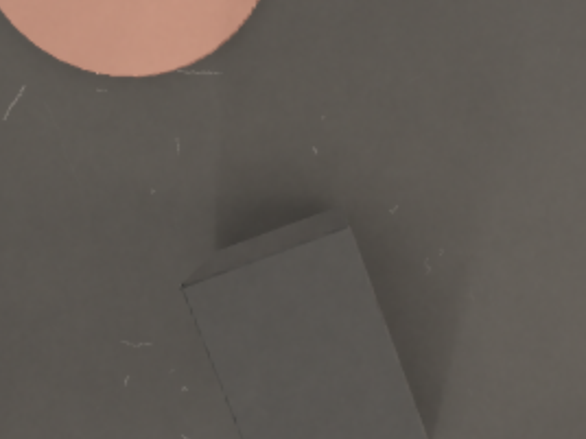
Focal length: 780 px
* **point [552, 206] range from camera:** 24.9 cm
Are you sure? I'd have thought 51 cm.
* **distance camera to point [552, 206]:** 24.9 cm
